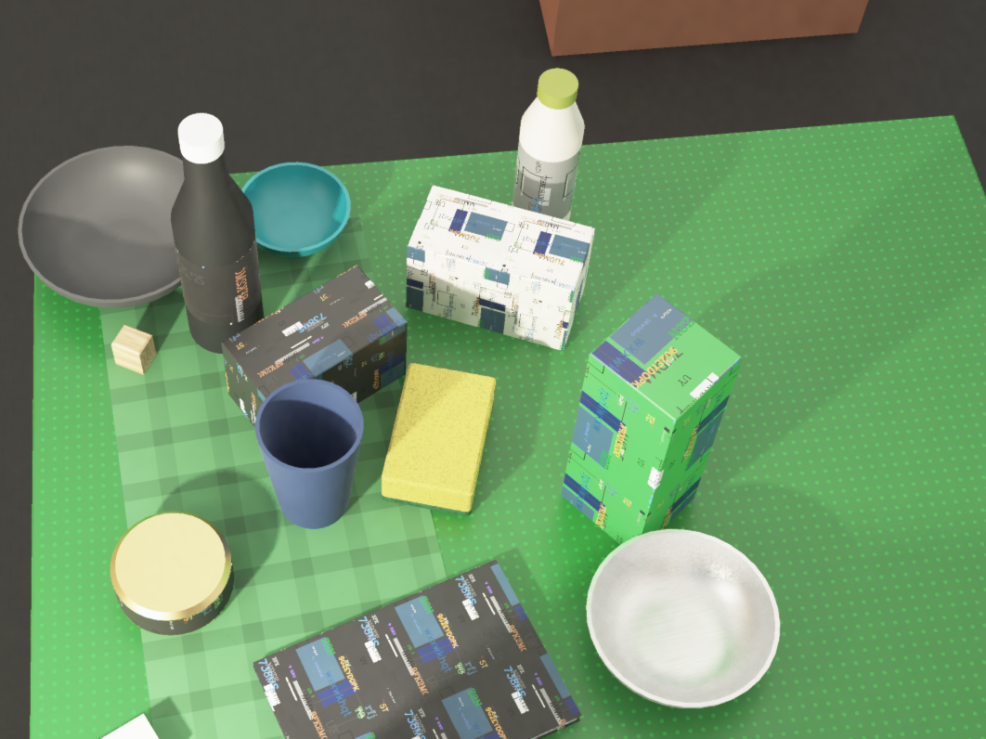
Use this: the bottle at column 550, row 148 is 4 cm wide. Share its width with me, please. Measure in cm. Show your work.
Real size = 4.0 cm, as given
Answer: 4.0 cm
